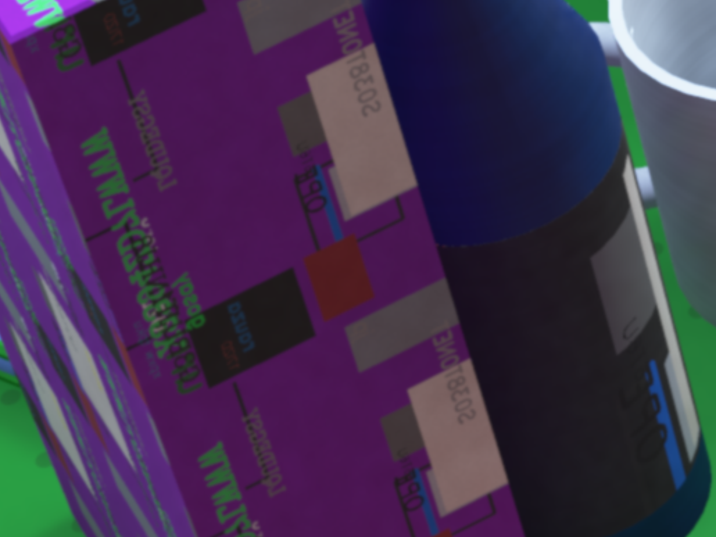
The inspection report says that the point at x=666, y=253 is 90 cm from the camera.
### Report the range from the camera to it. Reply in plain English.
The point at x=666, y=253 sits 90 cm from the camera.

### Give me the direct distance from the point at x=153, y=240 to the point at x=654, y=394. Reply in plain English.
In the real scene, the point at x=153, y=240 and the point at x=654, y=394 are separated by 19 cm, point to point.

